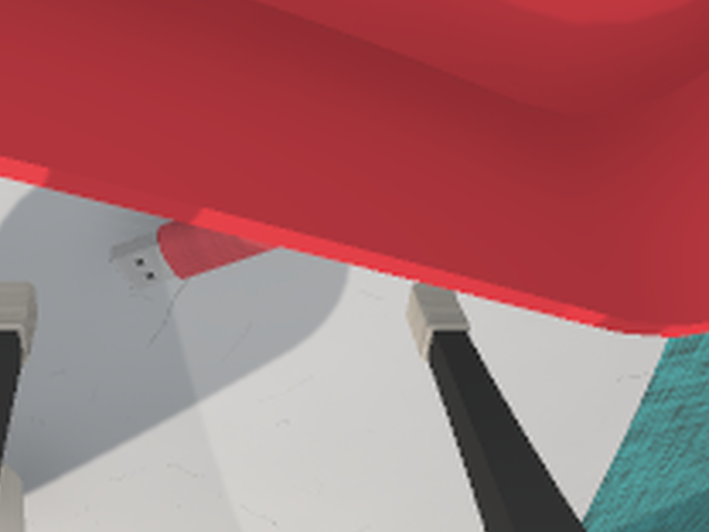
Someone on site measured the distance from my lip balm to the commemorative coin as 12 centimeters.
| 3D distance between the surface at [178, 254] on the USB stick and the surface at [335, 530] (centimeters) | 19.2 |
